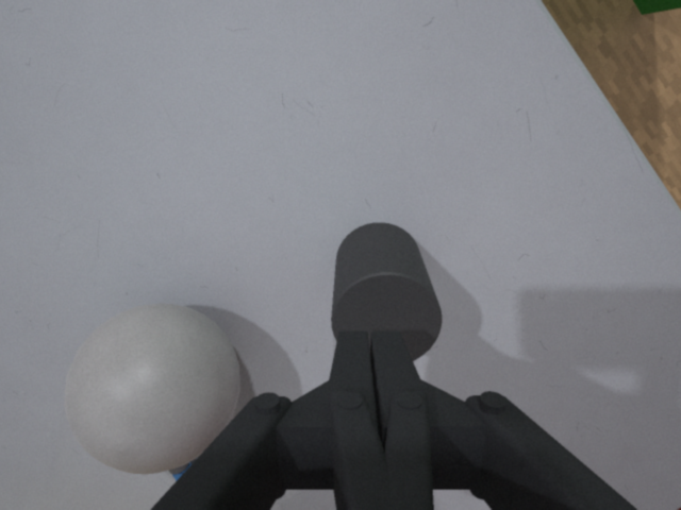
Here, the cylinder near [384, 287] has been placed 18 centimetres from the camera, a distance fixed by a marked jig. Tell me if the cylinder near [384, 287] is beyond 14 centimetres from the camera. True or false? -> True.
